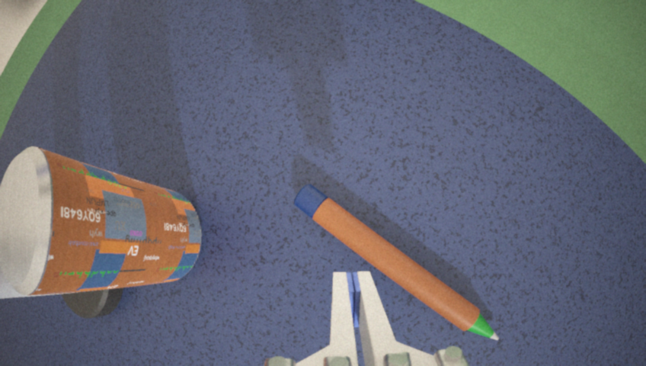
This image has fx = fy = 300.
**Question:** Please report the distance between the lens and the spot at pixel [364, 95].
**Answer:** Roughly 19.3 centimetres.

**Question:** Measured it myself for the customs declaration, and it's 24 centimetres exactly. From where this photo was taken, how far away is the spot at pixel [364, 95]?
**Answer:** 24 centimetres.

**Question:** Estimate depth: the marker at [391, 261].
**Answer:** Roughly 19.3 centimetres.

